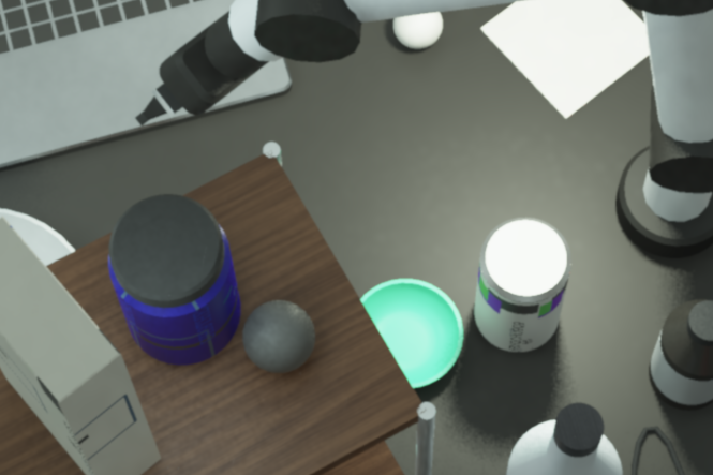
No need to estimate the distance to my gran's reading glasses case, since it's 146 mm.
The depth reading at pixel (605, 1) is 1711 mm.
